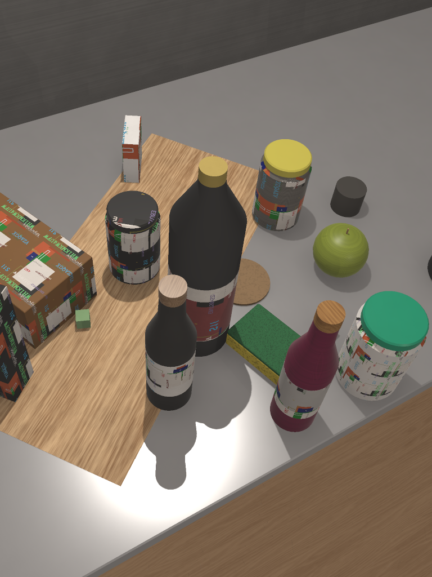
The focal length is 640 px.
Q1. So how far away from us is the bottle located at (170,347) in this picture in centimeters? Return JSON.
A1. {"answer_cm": 70.8}

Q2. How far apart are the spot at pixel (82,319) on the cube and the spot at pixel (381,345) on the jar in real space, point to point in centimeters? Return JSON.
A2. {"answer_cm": 40}

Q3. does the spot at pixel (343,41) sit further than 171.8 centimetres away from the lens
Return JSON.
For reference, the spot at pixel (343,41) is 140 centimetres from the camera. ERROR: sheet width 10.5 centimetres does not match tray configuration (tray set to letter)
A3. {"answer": false}

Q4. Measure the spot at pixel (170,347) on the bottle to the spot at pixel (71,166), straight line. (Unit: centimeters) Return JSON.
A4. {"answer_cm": 51.2}

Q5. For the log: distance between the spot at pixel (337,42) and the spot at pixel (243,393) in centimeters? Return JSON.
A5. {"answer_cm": 89.1}

